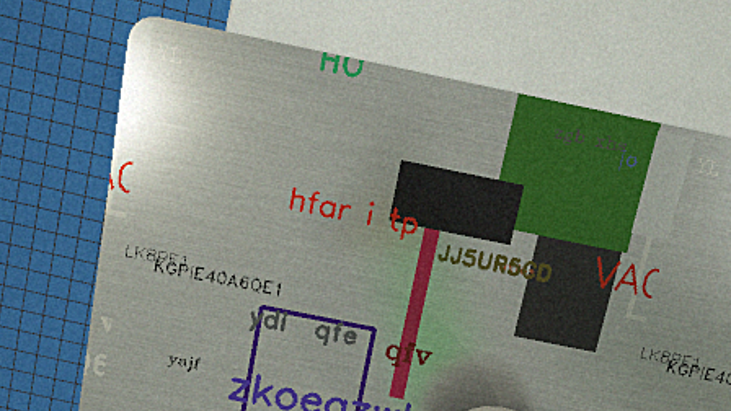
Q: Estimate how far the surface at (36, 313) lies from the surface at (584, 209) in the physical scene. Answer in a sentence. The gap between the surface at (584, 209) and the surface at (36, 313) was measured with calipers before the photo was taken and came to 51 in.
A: Taking depth into account, the surface at (584, 209) and the surface at (36, 313) are 51 in apart.
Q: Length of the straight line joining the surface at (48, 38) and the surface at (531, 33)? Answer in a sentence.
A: As the crow flies, the surface at (48, 38) to the surface at (531, 33) is 46.7 in.
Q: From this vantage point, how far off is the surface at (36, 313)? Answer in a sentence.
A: Relative to the camera, the surface at (36, 313) sits at a depth of 49.5 in.
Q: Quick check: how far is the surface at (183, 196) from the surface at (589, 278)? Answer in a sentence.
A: The direct distance between the surface at (183, 196) and the surface at (589, 278) works out to 8.6 in.
